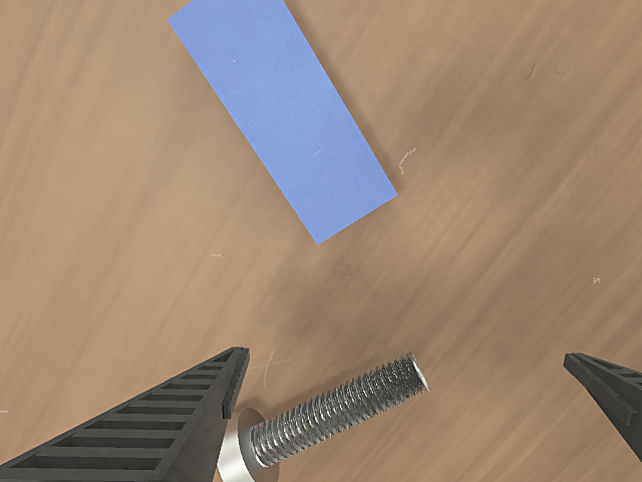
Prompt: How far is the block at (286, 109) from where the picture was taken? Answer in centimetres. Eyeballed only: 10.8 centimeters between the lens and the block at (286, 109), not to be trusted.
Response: 11.8

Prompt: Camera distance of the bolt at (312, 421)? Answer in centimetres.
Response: 14.2

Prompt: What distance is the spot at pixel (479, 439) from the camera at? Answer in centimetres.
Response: 16.9

